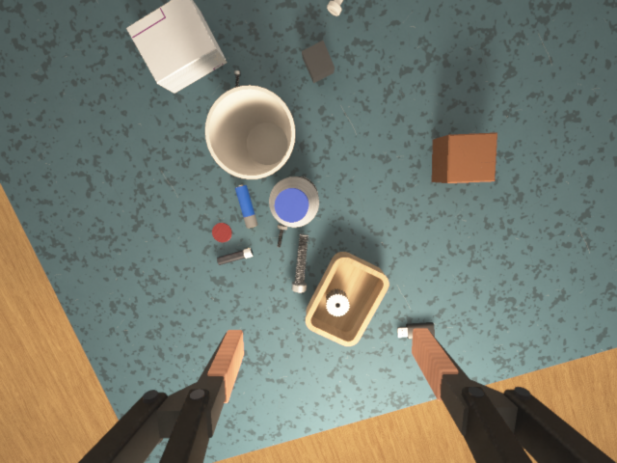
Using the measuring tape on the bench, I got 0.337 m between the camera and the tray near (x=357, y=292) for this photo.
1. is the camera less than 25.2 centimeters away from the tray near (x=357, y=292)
No
